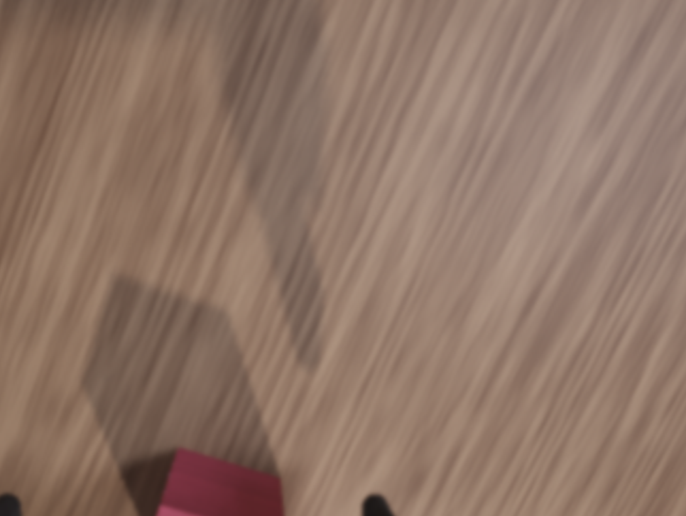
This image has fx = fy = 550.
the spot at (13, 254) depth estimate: 130 mm
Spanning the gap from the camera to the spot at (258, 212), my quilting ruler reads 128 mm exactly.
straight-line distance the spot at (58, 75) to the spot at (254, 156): 47 mm
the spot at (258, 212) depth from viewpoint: 128 mm
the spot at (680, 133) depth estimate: 143 mm
